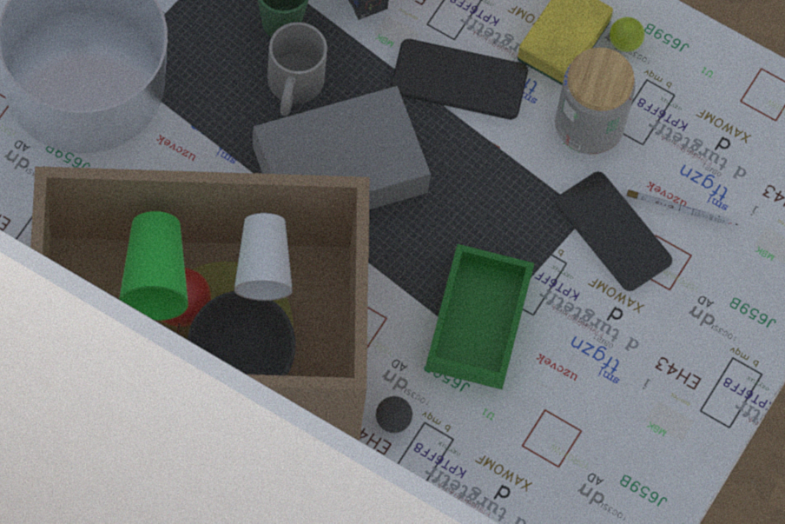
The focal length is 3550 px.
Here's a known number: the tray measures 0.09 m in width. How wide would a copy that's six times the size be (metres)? 0.54
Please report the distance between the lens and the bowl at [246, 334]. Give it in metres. 3.99
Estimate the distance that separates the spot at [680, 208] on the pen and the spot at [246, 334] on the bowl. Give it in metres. 0.53
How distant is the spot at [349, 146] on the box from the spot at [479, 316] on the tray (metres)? 0.25
